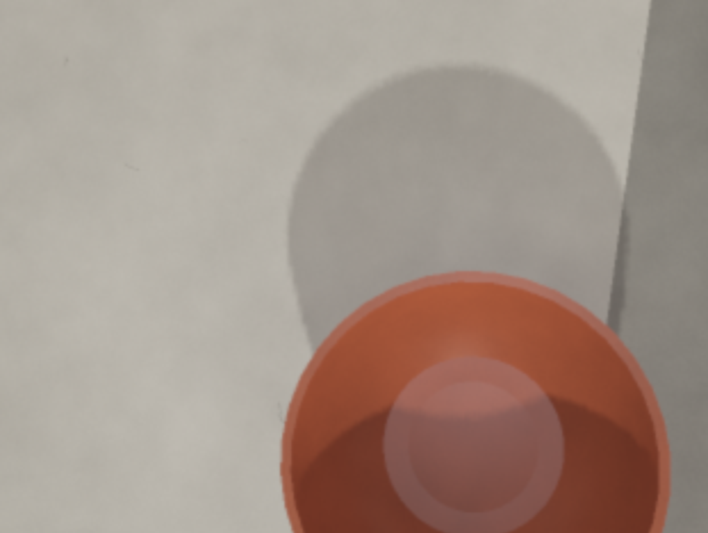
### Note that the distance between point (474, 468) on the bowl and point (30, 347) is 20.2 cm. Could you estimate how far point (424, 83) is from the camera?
37.9 cm

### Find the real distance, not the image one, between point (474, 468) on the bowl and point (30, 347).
20.2 cm

